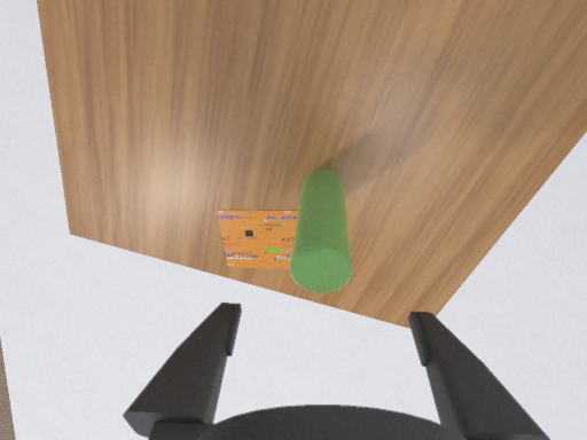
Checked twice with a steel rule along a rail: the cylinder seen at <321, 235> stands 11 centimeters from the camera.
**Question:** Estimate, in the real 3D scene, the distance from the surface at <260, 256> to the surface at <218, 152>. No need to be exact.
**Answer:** ~7 centimeters

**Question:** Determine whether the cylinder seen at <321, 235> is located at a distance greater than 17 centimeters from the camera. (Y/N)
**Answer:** N

